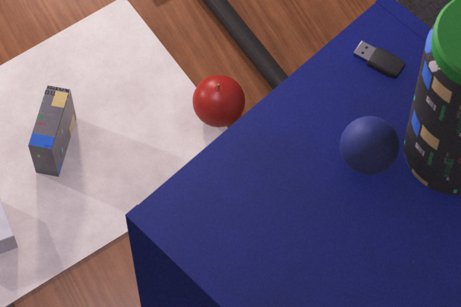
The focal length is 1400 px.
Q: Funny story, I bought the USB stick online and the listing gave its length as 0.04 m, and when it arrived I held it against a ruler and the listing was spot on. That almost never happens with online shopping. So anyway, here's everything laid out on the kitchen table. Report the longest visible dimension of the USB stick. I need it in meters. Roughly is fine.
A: 0.04 m
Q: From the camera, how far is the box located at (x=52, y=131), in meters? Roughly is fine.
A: 1.79 m
